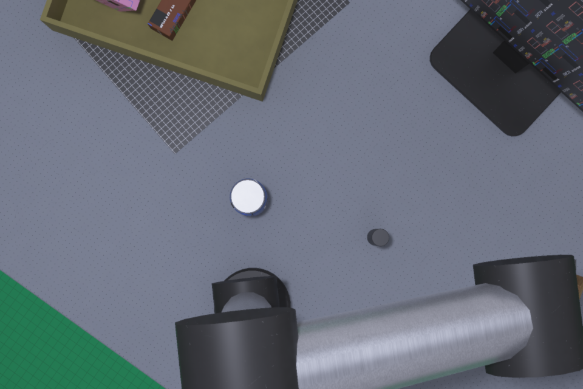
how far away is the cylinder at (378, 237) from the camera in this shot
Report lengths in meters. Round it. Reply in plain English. The cylinder at (378, 237) is at a depth of 1.38m.
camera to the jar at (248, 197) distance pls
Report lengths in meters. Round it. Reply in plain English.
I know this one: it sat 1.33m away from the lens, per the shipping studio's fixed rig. The jar at (248, 197) has a depth from the camera of 1.33m.
